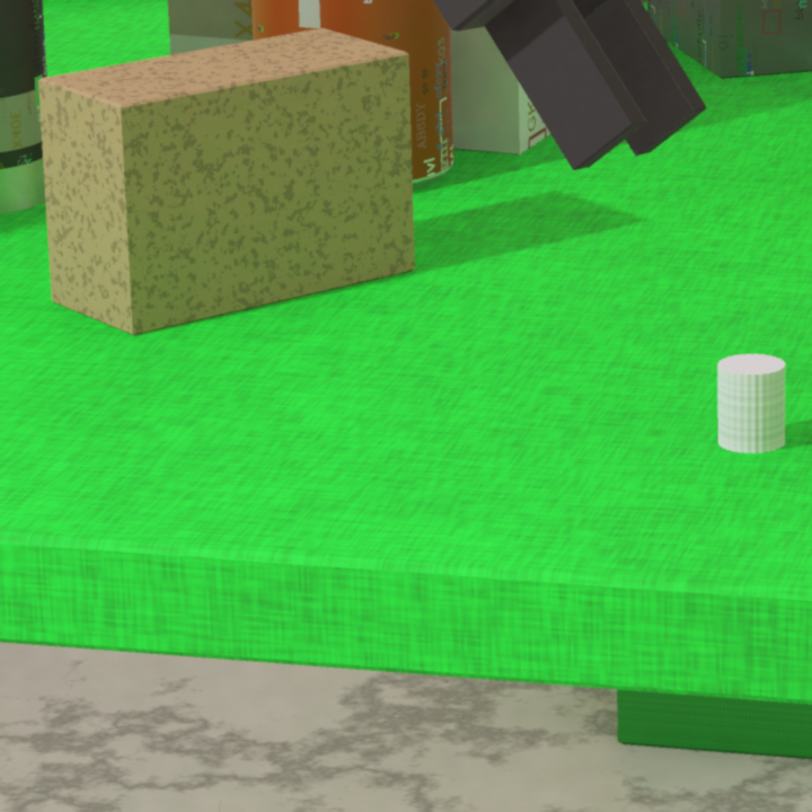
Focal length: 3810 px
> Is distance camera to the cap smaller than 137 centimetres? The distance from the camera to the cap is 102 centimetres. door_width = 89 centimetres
yes
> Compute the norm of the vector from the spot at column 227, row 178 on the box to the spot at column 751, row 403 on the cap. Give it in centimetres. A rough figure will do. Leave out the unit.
20
